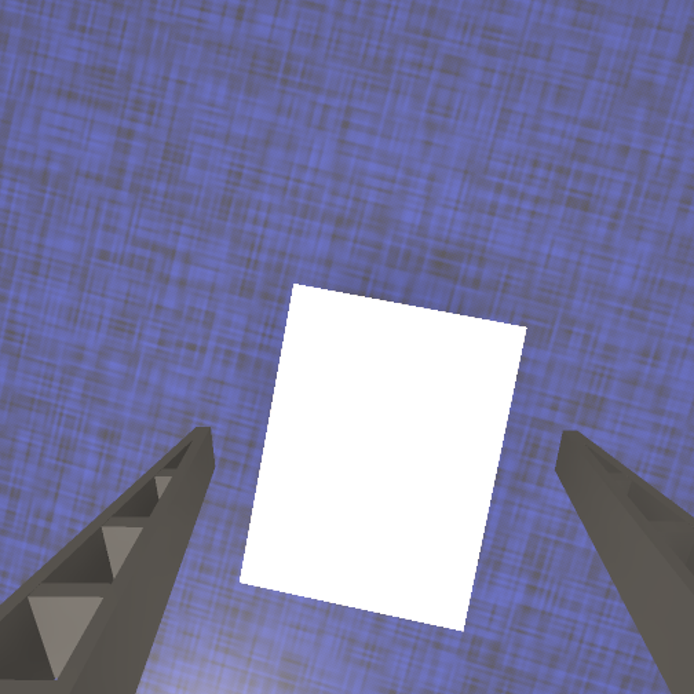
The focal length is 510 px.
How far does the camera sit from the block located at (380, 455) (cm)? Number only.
12.6
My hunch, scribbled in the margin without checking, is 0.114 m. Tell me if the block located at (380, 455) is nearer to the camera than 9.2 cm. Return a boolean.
False
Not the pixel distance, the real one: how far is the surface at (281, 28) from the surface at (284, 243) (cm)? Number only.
7.6
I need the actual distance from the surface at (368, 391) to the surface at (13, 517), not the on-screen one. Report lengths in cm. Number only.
16.1
